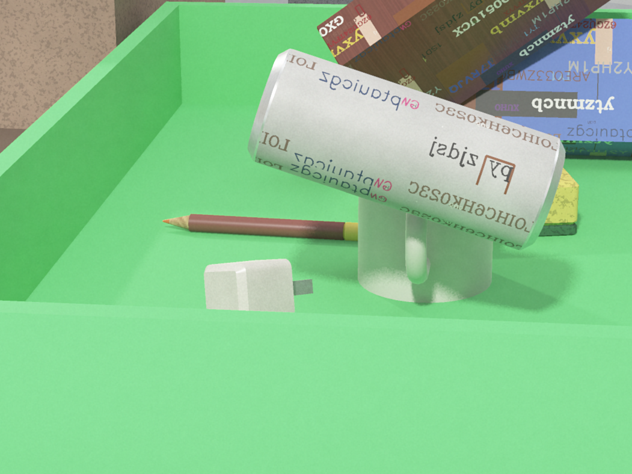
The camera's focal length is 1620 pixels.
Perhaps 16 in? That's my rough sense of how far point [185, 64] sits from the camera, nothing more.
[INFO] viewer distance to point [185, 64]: 45.8 in.
